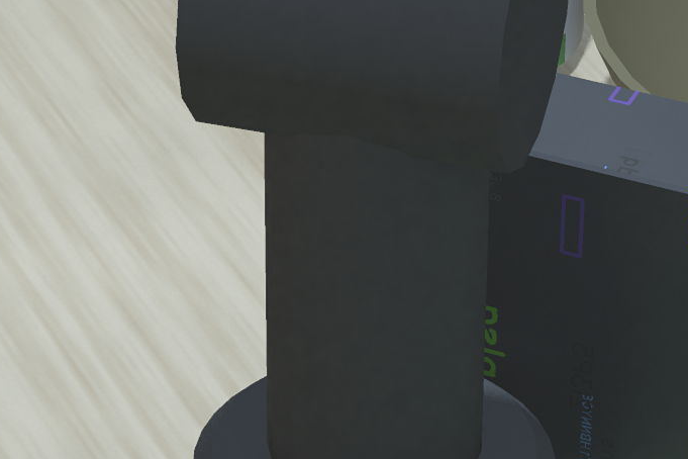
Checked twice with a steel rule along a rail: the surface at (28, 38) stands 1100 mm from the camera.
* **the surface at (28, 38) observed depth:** 1100 mm
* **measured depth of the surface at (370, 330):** 819 mm
